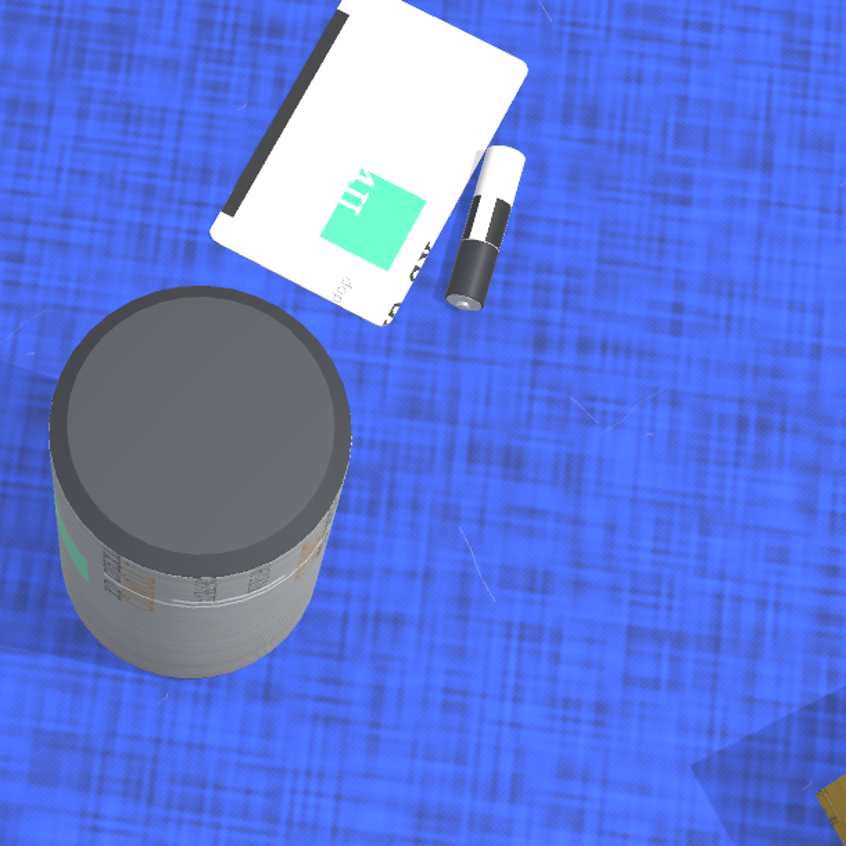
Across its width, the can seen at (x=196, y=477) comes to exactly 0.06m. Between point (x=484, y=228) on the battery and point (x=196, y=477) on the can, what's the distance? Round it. 0.16m
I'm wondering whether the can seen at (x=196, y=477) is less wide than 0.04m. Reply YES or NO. NO
